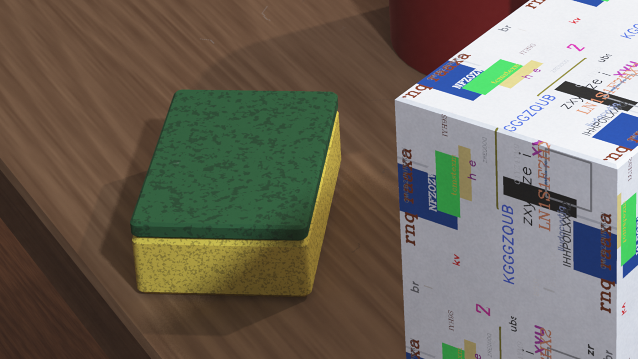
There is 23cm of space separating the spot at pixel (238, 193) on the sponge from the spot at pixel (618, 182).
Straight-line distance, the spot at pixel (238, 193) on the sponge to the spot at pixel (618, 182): 23cm.
